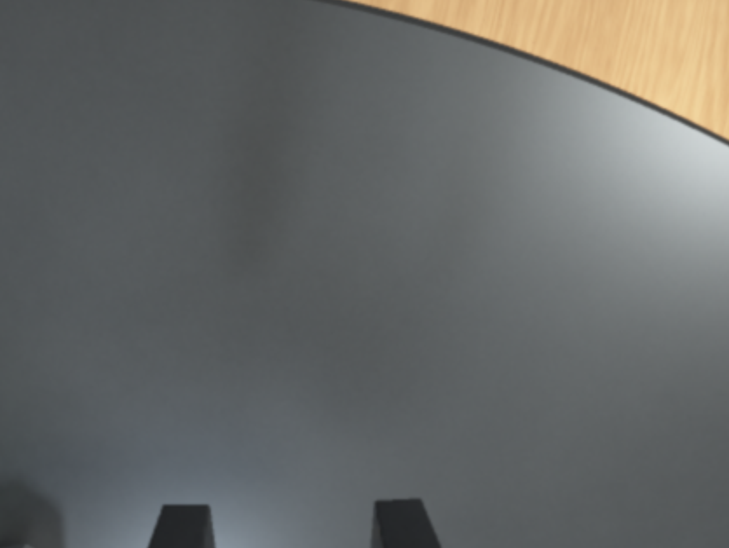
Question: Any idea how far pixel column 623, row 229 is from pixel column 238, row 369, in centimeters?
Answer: 9.5 cm

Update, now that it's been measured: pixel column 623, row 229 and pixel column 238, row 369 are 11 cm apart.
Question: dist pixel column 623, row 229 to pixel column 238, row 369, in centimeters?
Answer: 11 cm

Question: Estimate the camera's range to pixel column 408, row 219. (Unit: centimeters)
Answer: 14.6 cm

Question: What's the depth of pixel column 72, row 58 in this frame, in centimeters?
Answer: 12.3 cm

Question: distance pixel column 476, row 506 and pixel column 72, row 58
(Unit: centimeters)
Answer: 17 cm

